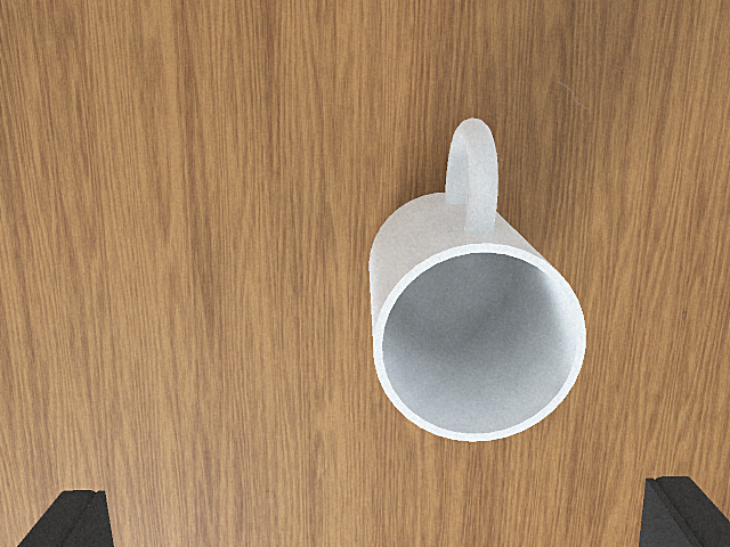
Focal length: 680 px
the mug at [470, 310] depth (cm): 32.7
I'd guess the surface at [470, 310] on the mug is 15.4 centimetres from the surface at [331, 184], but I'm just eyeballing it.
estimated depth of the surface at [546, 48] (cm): 29.7
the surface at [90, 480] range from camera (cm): 35.5
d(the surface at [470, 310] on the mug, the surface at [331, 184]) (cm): 9
